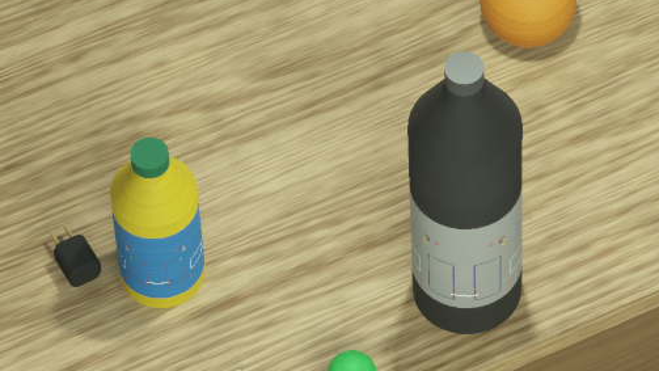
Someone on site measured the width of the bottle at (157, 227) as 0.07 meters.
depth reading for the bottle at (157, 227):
3.9 meters
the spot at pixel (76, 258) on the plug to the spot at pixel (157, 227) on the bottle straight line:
0.13 meters
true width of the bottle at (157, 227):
0.07 meters
